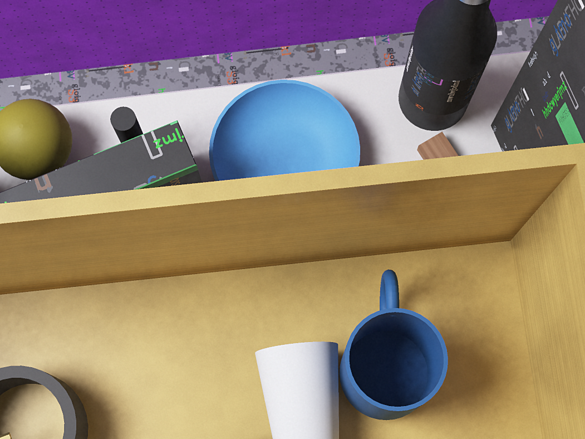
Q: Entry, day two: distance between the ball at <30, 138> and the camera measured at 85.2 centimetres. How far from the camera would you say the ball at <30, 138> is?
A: 85.2 centimetres
